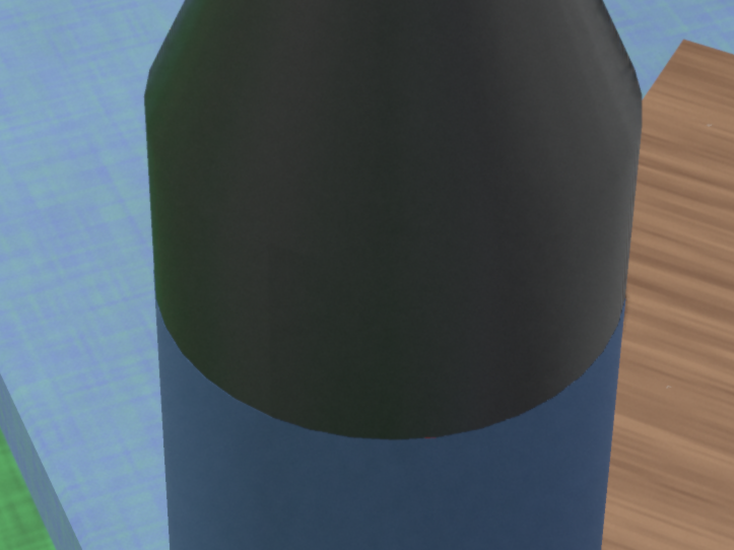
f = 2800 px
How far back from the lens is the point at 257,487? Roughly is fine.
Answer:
Maybe 17 inches.
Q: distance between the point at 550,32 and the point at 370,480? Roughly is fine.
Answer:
approx 3 inches
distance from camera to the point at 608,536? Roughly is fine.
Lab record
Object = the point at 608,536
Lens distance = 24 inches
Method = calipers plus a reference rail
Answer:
From what you told me, 24 inches.
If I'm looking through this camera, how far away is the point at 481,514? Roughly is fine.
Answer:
17 inches.
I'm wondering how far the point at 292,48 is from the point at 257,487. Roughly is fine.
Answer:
Straight line: 3 inches.
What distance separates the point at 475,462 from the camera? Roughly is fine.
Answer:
That's 17 inches.
